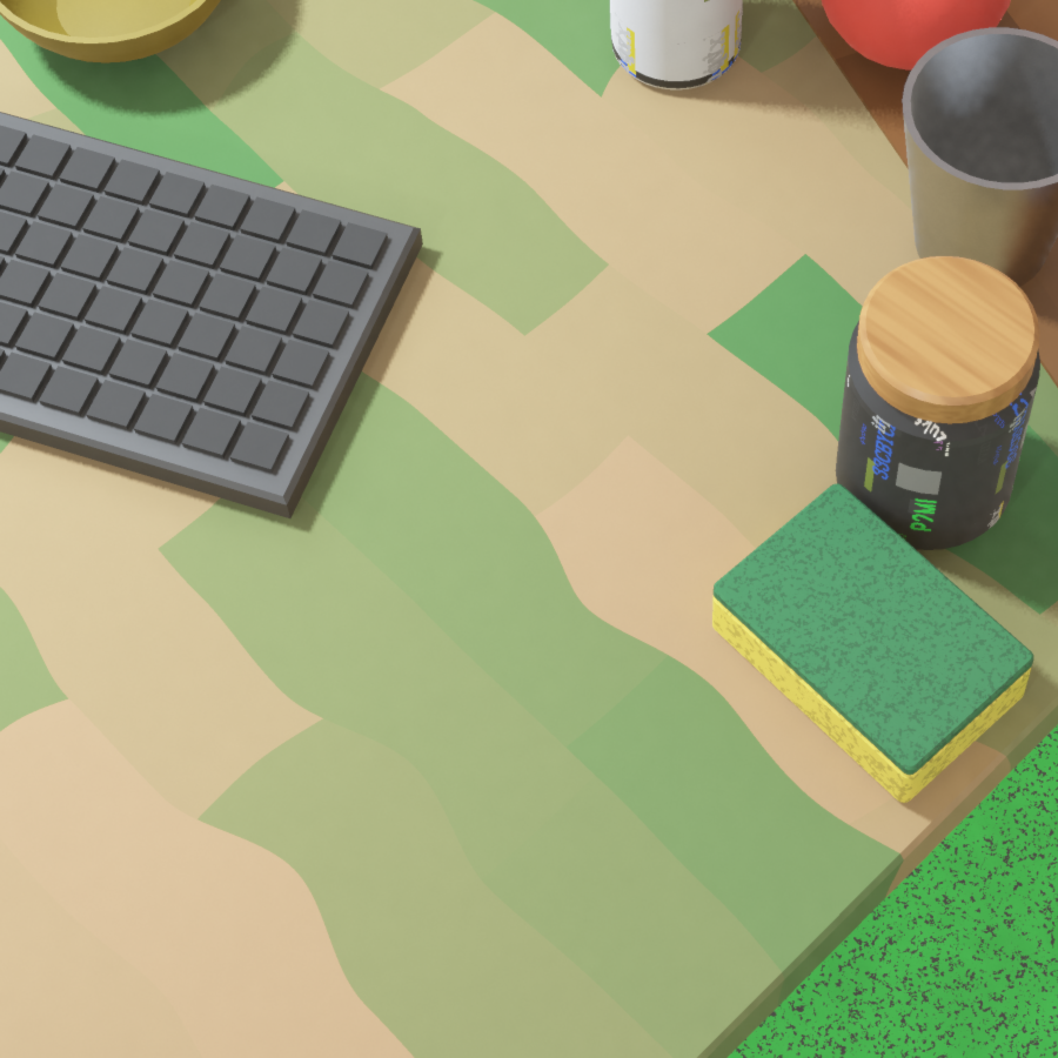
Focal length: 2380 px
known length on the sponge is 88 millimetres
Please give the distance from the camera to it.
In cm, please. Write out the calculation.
Physical span = 8.8 cm (given)
Opposite edges: (766, 540), (976, 737)
Apparent span = √((976 - 766)² + (737 - 540)²) = 288 px
Depth = focal length · physical span / apparent span = 2380 · 8.8 / 288 = 72.7 cm
